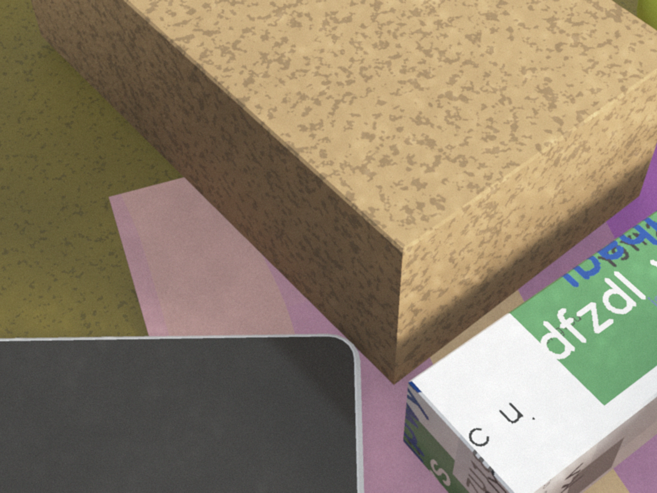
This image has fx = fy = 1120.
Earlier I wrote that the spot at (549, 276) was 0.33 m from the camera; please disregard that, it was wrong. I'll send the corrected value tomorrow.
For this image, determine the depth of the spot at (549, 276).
0.389 m.
